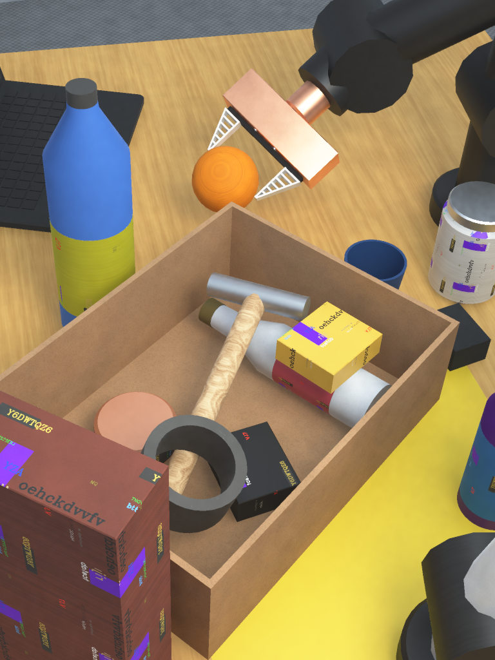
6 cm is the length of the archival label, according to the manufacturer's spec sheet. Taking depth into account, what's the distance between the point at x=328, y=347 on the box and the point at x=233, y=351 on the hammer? 10 cm.
